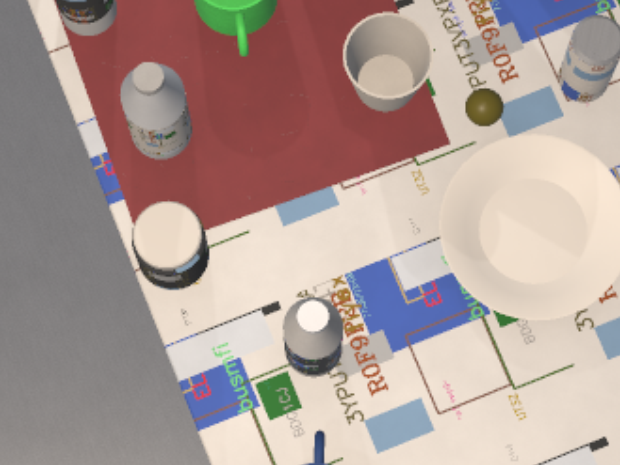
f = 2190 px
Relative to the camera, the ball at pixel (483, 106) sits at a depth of 2.2 m.
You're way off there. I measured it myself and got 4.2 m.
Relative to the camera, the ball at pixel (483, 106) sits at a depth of 4.2 m.
